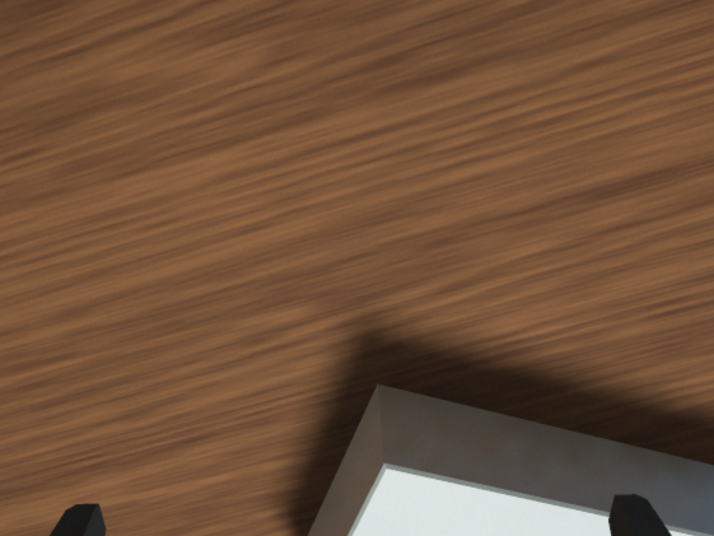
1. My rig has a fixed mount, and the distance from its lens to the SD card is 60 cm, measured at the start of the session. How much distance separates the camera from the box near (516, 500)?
About 18.3 cm
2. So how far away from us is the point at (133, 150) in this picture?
About 16.3 cm
